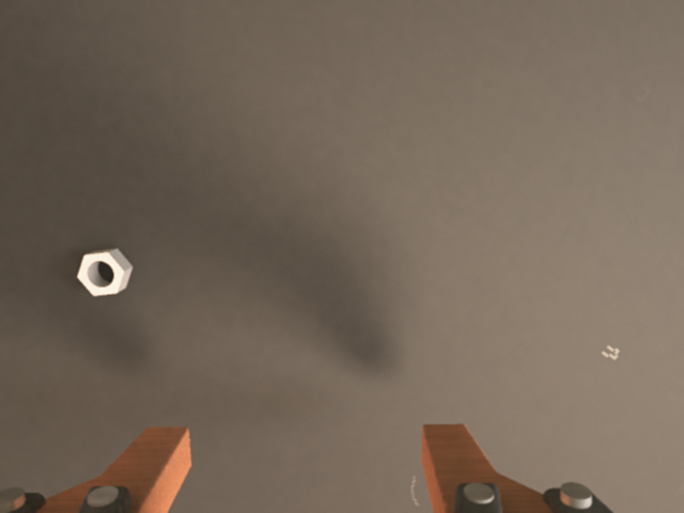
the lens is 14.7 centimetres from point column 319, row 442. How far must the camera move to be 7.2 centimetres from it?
7.5 centimetres
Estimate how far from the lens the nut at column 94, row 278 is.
13.7 centimetres
